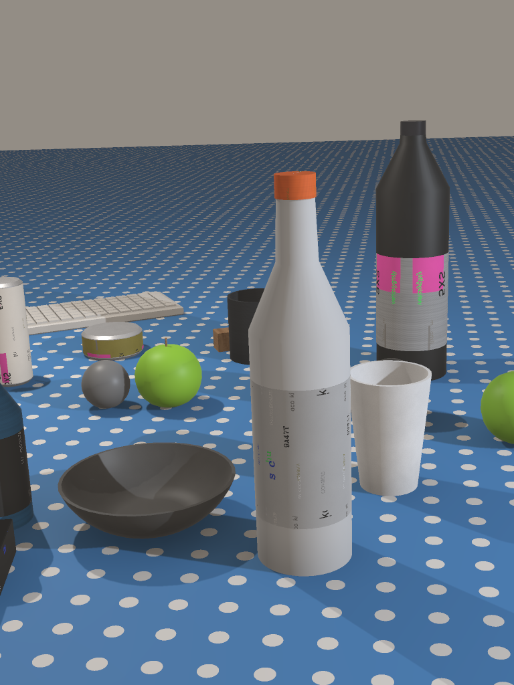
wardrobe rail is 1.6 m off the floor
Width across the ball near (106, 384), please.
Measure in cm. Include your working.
Distance ≈ 107.0 cm
Edges: (88, 401), (123, 367)
Apparent size = √((123 - 88)² + (401 - 367)²) = 49 px
Focal length ≈ 920 px
Actual size = distance × apparent size / focal length = 107.0 × 49 / 920 = 5.7 cm
